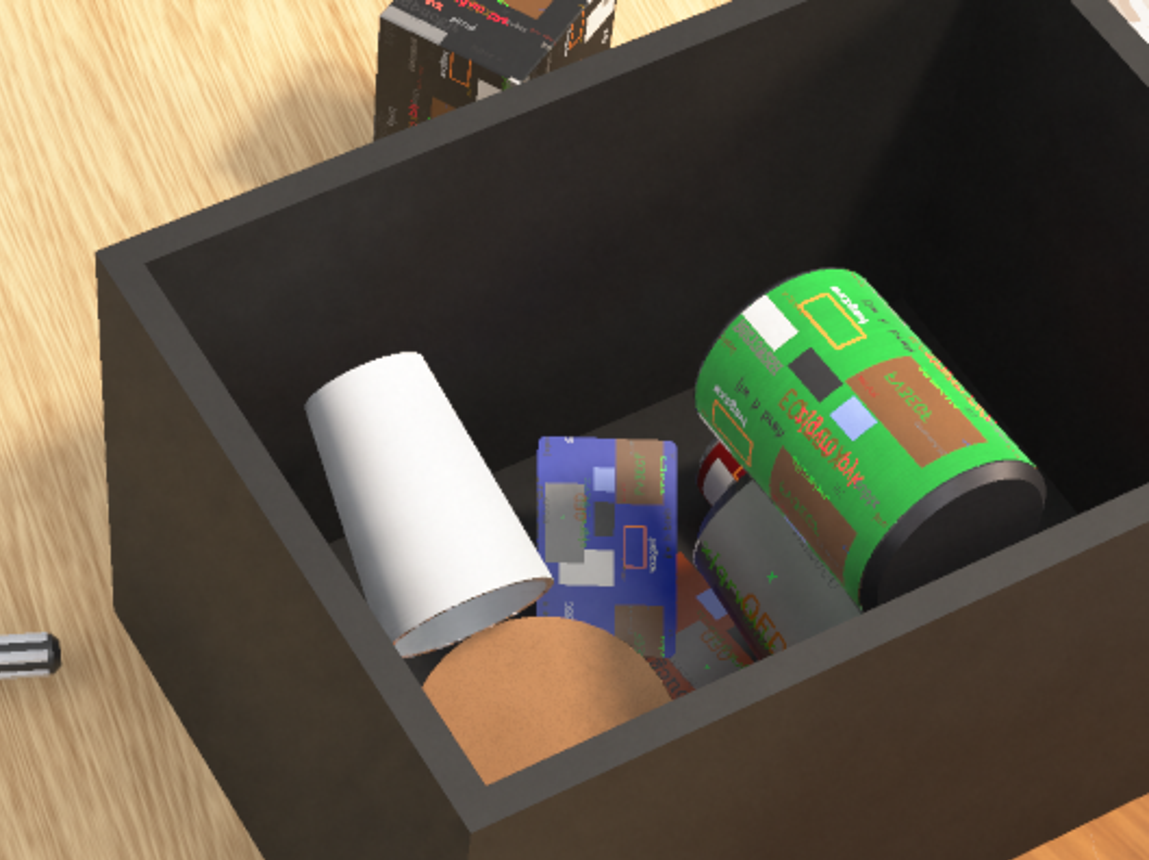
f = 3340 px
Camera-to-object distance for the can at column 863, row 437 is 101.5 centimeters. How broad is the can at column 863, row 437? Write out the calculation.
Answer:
Depth: about 101.5 cm (given)
Edges: (780, 510), (945, 372)
Apparent span = sqrt((945 - 780)^2 + (510 - 372)^2) = 215 px
Real span = depth * apparent span / focal length = 101.5 * 215 / 3340 = 6.5 cm
